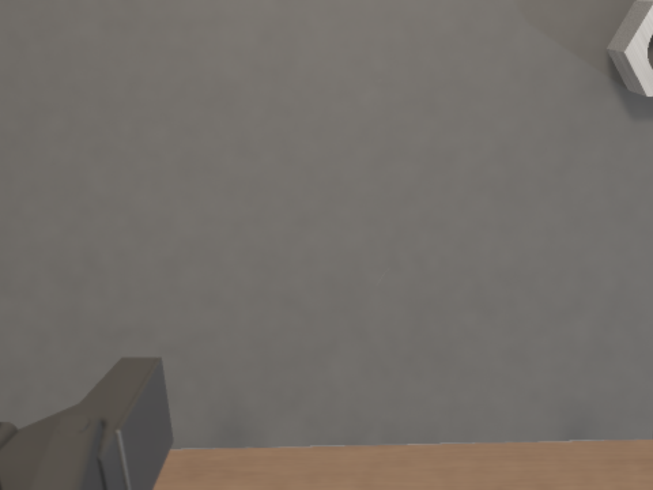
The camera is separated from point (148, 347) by 8.9 in.
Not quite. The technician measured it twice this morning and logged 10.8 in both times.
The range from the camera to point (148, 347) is 10.8 in.
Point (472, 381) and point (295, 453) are 58.2 in apart.
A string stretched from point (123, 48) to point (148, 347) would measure 4.9 in.
